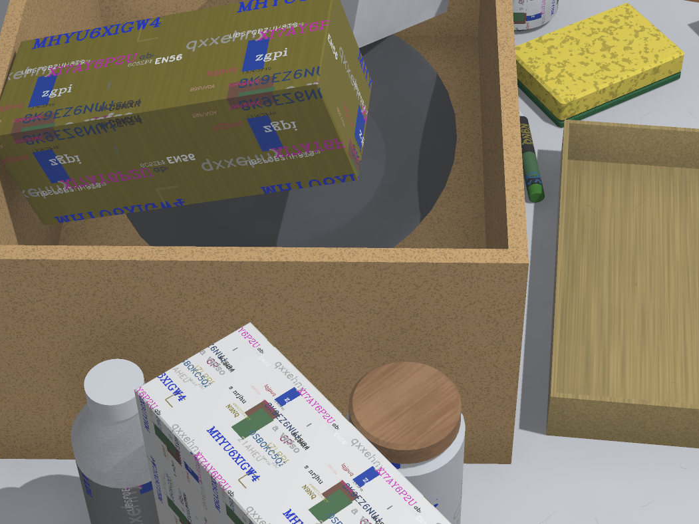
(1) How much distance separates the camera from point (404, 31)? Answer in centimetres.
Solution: 118.9 cm
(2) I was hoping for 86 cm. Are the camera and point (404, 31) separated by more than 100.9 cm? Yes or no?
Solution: yes
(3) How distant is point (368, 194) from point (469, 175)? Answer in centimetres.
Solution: 12.1 cm
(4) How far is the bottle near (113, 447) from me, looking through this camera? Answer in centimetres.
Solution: 81 cm
